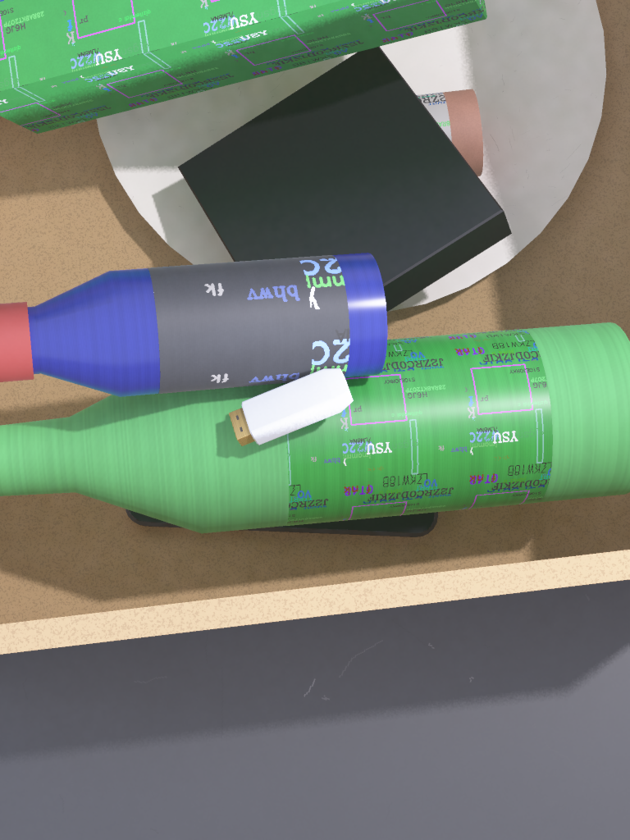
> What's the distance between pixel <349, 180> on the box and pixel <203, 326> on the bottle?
About 14.3 cm, straight-line.
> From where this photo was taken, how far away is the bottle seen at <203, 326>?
I'd estimate 54 cm.
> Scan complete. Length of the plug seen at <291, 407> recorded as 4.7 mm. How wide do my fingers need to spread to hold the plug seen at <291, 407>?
Around 1.8 cm across.
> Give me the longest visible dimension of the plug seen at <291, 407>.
About 4.7 cm, going by the photo. Is 4.7 mm a typo?
